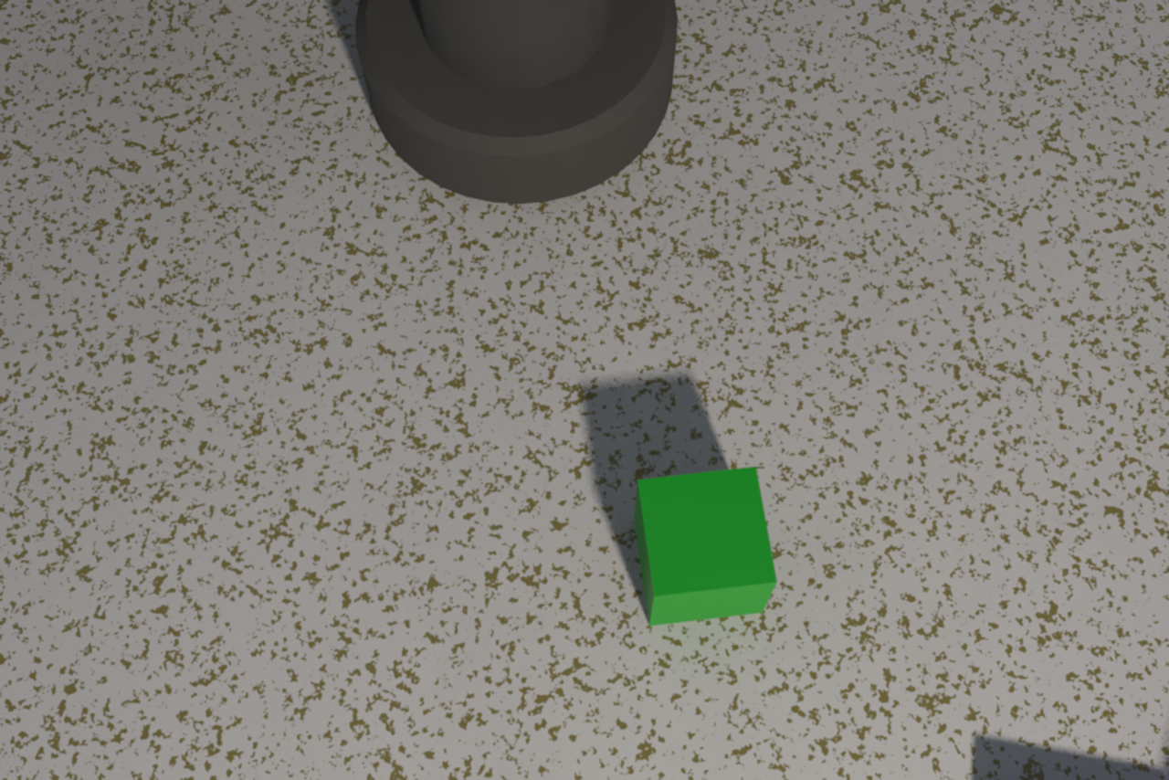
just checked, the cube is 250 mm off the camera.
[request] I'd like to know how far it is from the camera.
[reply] 250 mm
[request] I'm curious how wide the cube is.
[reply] About 25 mm
